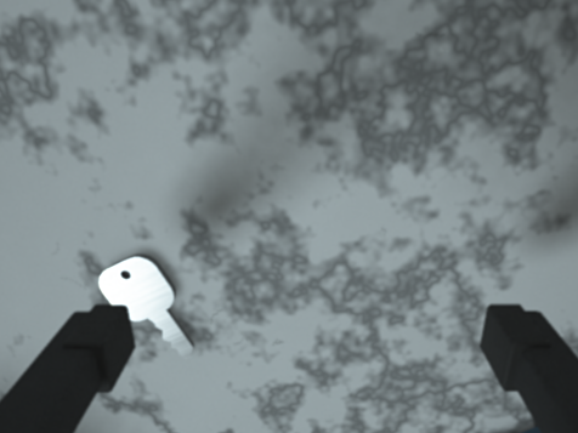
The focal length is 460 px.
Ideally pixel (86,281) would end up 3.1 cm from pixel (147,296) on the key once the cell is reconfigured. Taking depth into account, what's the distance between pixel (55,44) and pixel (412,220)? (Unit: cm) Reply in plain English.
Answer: Measured point to point, pixel (55,44) and pixel (412,220) are 12 cm apart.
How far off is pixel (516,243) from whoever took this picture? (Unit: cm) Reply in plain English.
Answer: Along the camera's viewing axis, pixel (516,243) is 14.9 cm out.
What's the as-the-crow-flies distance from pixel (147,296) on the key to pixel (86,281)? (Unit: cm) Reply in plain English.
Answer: Taking depth into account, pixel (147,296) on the key and pixel (86,281) are 2.3 cm apart.
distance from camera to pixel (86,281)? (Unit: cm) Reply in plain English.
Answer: Pixel (86,281) sits 16.5 cm from the camera.
